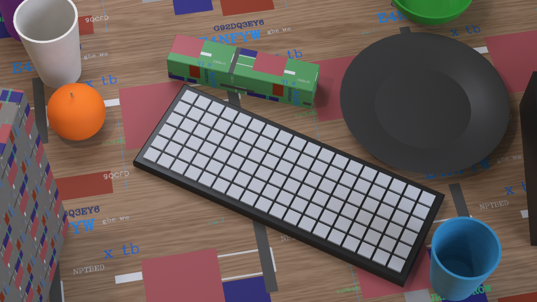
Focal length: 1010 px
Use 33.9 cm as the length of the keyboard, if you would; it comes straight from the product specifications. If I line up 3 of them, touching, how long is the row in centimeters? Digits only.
101.7
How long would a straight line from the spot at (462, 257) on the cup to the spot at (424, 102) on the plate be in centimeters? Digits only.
21.1
